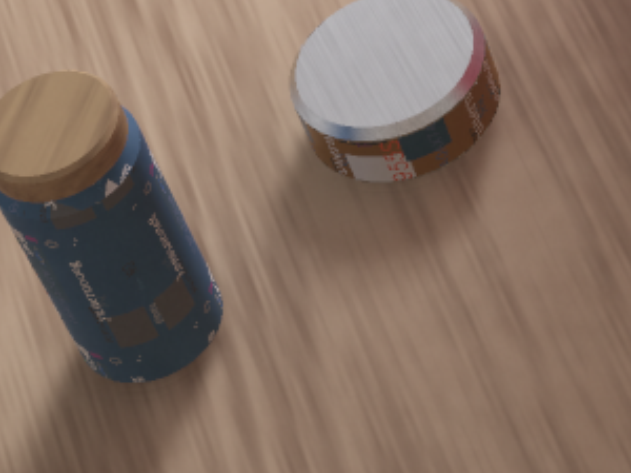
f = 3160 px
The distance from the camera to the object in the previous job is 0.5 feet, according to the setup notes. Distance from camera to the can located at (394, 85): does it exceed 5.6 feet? no
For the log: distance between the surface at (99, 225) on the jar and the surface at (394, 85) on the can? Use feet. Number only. 0.5
